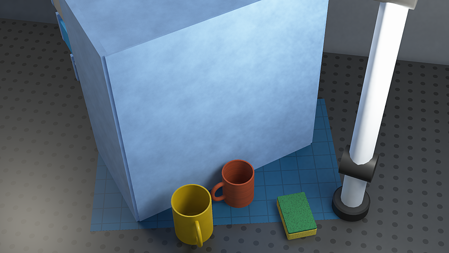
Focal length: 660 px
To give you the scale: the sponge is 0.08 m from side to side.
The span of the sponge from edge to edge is 0.08 m.
